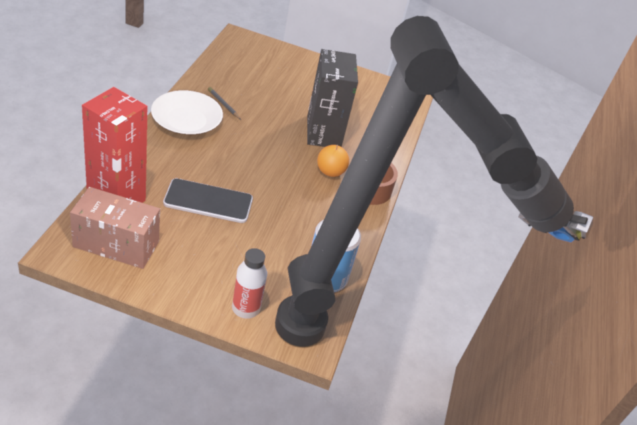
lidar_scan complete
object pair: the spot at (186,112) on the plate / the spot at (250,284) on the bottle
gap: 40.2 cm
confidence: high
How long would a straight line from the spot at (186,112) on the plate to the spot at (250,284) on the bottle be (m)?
0.402 m

